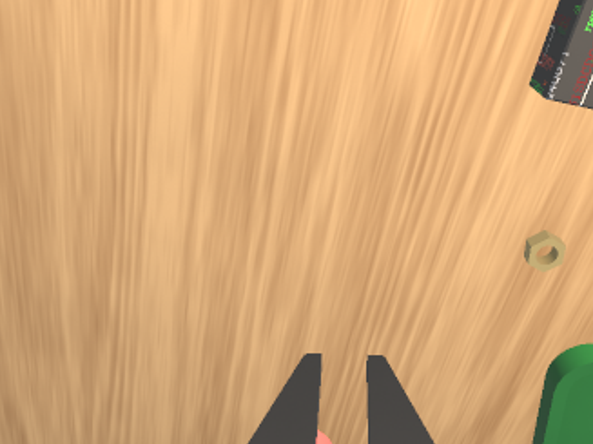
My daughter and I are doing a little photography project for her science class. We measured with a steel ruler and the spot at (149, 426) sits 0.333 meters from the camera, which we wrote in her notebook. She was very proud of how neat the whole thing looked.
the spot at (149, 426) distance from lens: 0.333 meters
